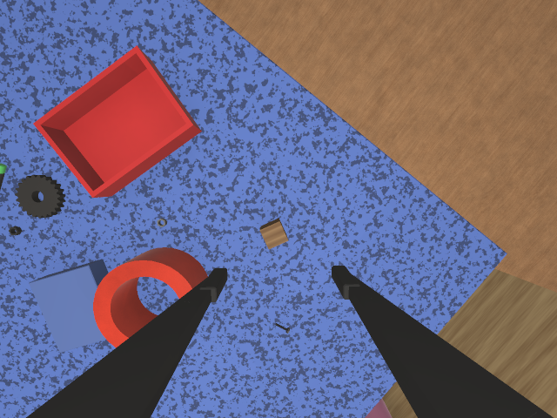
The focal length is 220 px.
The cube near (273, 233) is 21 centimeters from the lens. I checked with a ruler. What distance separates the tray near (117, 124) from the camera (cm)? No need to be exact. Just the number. 21
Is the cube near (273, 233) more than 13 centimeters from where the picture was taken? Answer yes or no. yes
